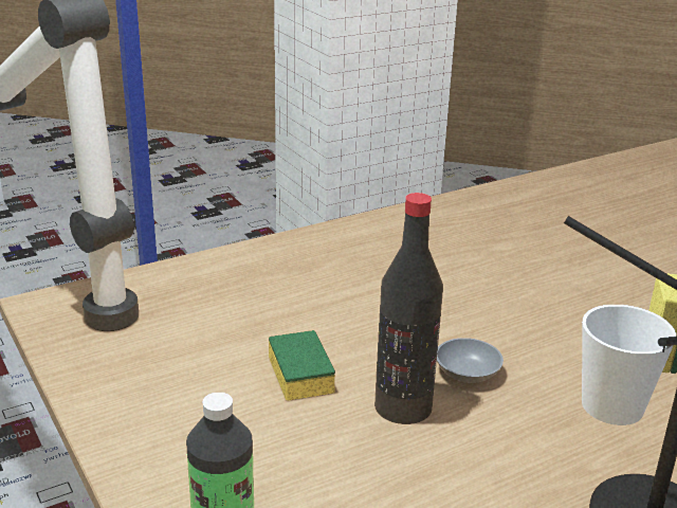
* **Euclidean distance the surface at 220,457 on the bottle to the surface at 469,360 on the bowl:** 47.6 centimetres.
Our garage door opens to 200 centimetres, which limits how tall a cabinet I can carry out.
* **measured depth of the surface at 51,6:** 111.7 centimetres.
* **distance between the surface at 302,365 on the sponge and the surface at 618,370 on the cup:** 47.4 centimetres.
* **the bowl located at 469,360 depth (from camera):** 127.4 centimetres.
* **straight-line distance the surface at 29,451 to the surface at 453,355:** 124.7 centimetres.
